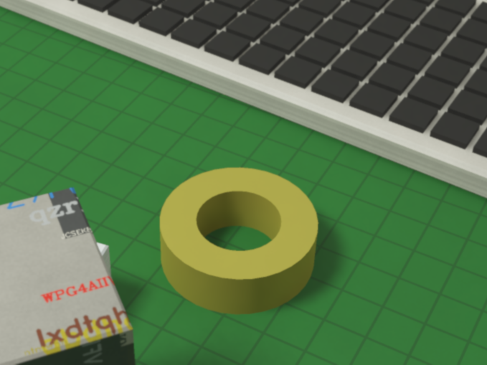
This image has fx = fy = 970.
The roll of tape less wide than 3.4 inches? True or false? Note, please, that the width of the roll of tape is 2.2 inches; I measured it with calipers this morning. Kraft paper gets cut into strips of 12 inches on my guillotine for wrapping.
True.
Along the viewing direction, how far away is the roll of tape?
About 13.3 inches.
